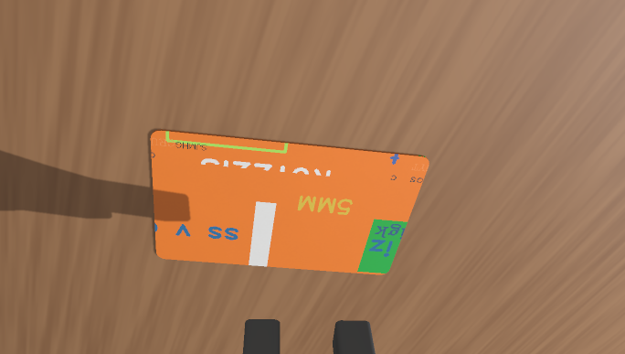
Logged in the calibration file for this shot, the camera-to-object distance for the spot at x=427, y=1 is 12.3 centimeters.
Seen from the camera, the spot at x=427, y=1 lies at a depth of 12.3 centimeters.
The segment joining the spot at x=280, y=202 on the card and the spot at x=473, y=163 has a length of 6.3 centimeters.
